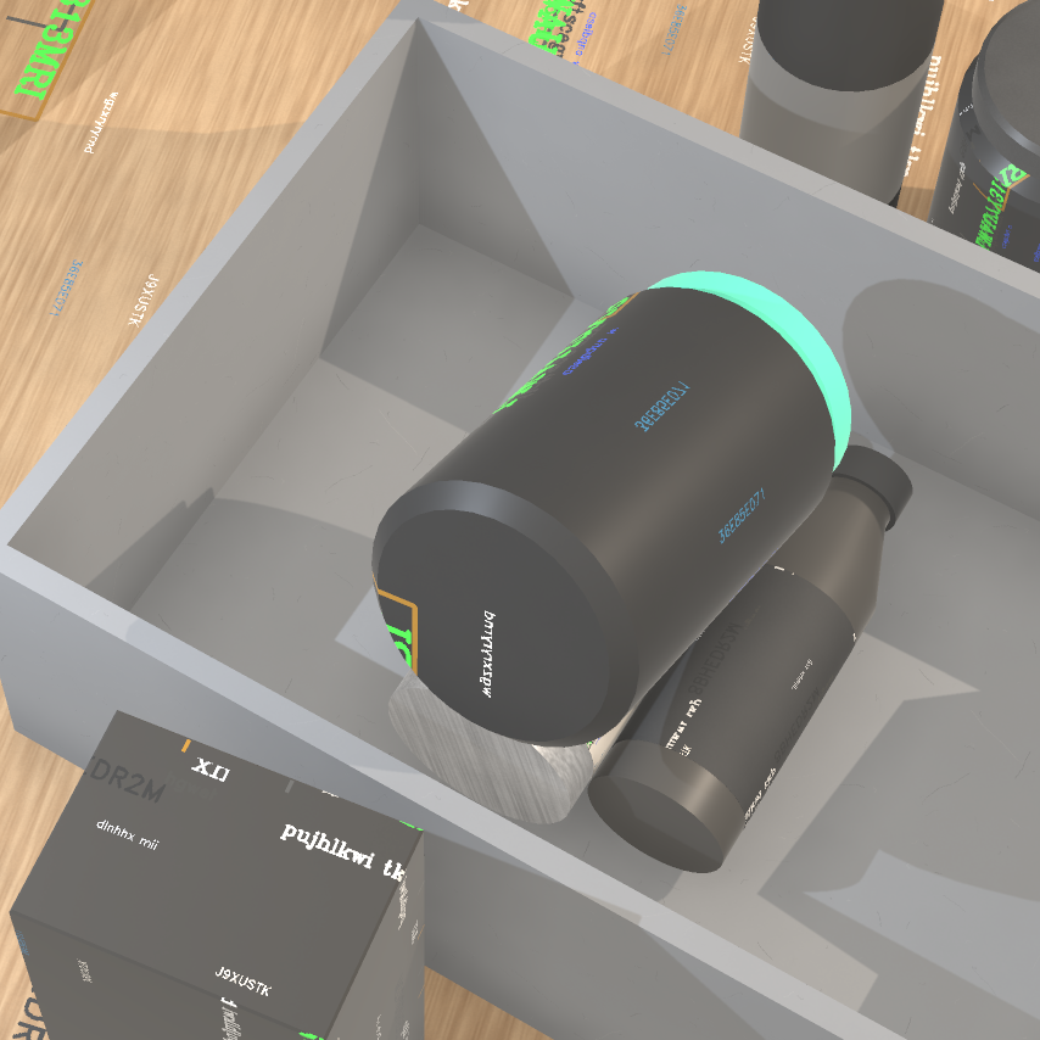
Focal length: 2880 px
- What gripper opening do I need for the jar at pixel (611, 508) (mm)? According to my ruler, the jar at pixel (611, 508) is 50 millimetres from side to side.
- 50 mm
